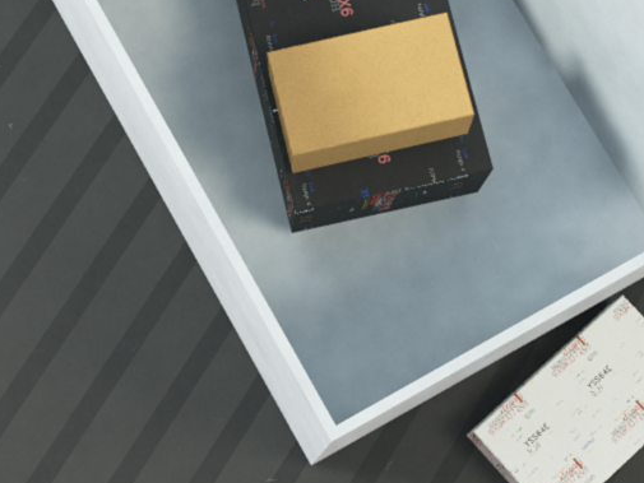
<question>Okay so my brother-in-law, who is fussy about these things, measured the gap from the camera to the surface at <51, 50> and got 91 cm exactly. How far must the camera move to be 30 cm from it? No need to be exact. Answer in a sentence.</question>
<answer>Going by the figure you gave, it's 61 cm.</answer>
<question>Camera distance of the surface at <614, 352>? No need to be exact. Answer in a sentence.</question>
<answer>The depth of the surface at <614, 352> is 86 cm.</answer>
